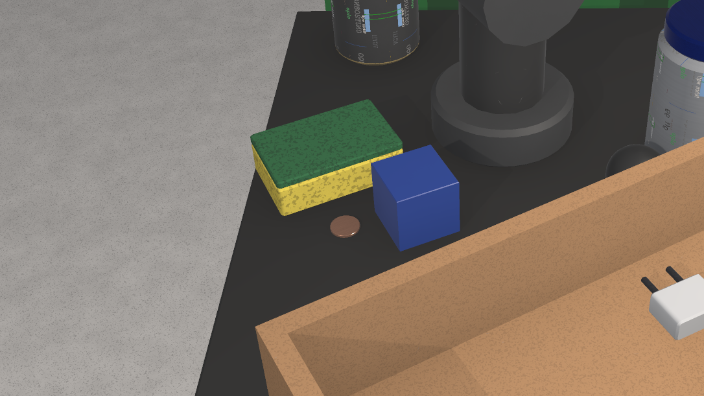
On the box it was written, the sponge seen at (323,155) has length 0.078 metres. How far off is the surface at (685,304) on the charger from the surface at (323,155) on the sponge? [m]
0.205 metres
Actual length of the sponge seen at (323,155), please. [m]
0.078 metres
